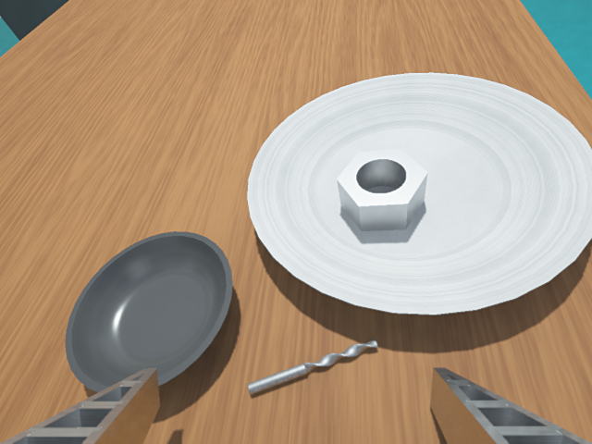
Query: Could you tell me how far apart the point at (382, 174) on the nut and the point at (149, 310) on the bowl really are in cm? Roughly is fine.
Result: ~14 cm
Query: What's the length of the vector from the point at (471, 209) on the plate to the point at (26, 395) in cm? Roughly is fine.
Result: ~23 cm
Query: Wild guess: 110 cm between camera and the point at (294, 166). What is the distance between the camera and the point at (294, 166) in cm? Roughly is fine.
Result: ~21 cm
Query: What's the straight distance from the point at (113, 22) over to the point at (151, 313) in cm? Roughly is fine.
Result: ~49 cm
